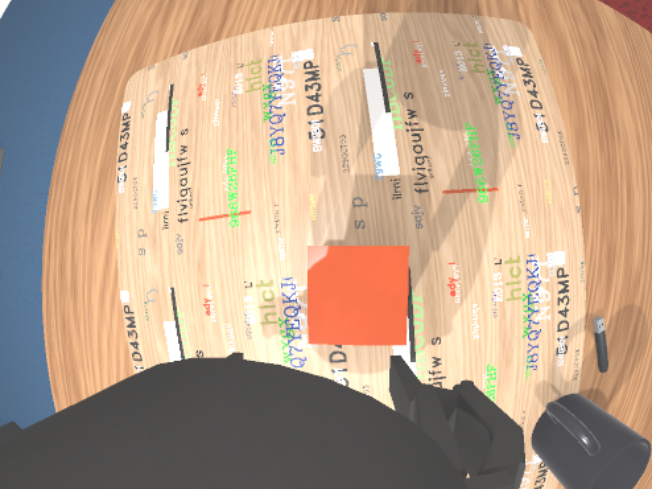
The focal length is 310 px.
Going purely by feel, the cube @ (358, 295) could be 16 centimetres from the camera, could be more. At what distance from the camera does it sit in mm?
About 162 millimetres from the camera.

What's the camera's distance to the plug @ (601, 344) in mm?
Depth: 181 millimetres.

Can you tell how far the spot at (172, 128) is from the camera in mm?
That's 239 millimetres.

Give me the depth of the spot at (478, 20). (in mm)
210 millimetres or so.

